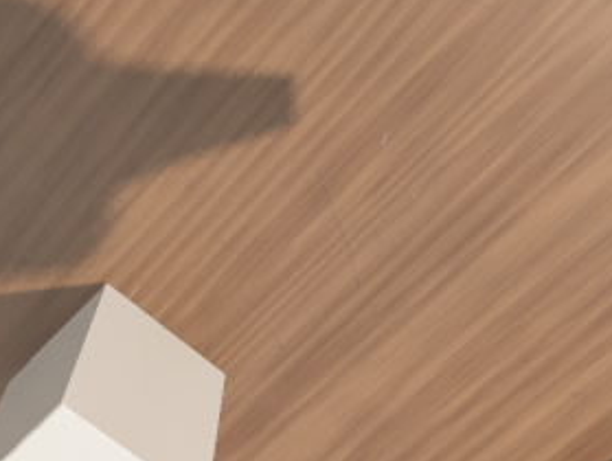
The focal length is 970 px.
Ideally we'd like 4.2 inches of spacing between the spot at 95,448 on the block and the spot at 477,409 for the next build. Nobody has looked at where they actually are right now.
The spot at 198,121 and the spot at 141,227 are 0.9 inches apart.
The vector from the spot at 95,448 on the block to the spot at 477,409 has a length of 3.2 inches.
